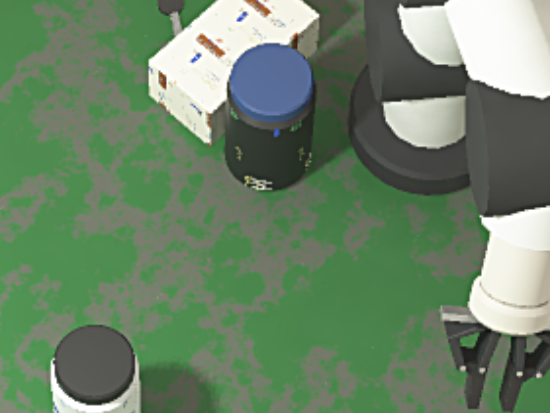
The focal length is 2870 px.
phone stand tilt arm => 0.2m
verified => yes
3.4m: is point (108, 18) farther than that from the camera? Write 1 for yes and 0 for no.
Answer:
0
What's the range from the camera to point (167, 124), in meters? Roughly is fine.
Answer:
I'd estimate 2.4m.
